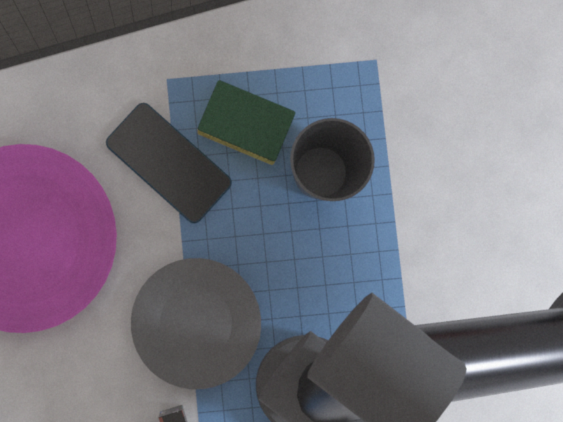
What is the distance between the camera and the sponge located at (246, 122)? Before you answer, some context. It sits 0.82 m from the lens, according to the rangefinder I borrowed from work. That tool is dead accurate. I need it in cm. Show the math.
Distance from the camera ≈ 82.0 cm (given)
So the depth is 82.0 cm.
